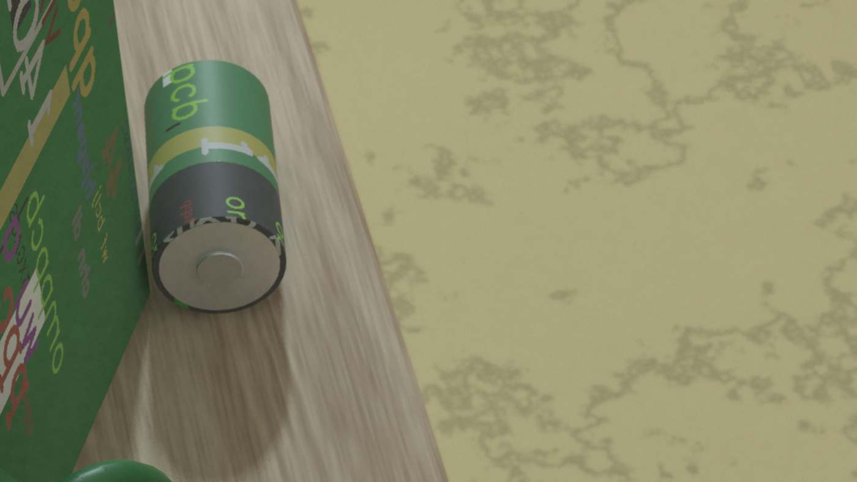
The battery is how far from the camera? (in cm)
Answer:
60.9
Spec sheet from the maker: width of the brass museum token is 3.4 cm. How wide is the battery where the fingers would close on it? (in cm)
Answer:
3.2
